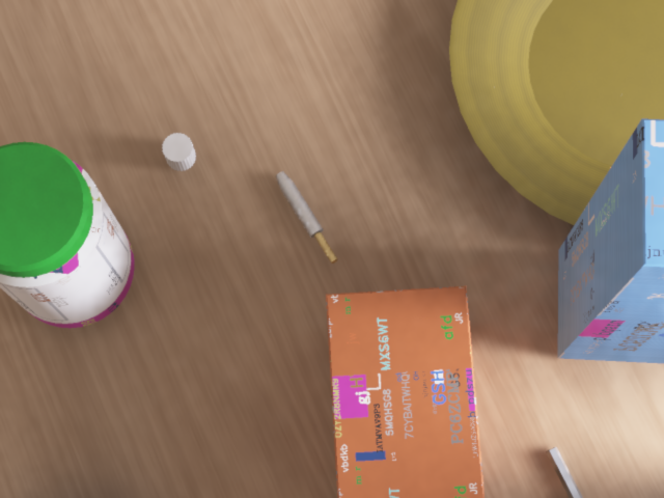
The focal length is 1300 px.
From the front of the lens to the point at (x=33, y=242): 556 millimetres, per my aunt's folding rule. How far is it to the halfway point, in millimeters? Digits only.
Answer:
278
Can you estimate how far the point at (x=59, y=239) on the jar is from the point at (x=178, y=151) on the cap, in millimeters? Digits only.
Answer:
132
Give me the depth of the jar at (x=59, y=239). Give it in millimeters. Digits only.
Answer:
556
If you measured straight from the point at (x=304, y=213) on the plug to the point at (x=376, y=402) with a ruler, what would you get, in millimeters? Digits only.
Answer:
132
